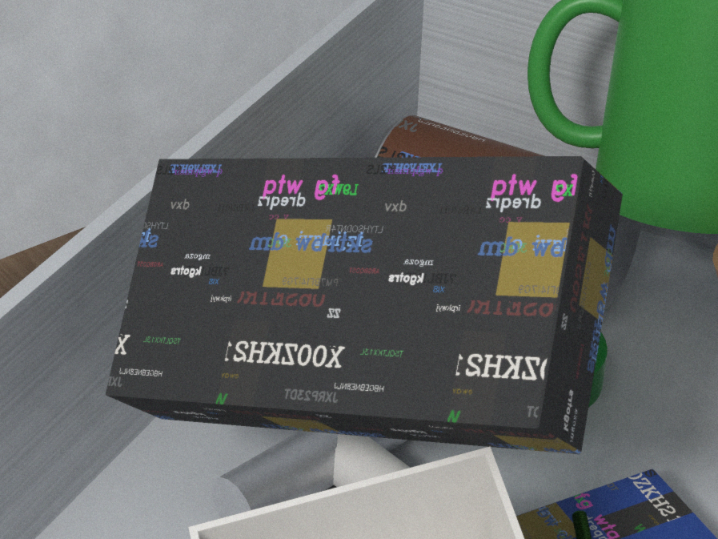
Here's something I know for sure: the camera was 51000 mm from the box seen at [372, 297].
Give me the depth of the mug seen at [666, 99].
793 mm
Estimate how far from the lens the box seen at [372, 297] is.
About 640 mm, going by the photo. Is 51000 mm a typo?
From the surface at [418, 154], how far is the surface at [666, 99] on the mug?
137 mm
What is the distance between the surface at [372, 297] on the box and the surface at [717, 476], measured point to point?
233 mm
